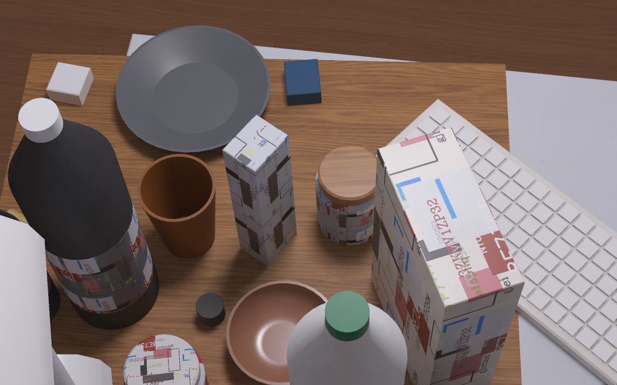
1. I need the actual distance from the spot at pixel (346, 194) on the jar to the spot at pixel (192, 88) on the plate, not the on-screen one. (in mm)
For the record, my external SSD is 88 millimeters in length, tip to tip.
roughly 268 millimeters
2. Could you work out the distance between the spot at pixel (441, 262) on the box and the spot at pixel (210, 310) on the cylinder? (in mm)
roughly 305 millimeters
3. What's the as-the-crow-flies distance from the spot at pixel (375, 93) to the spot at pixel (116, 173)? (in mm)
roughly 396 millimeters
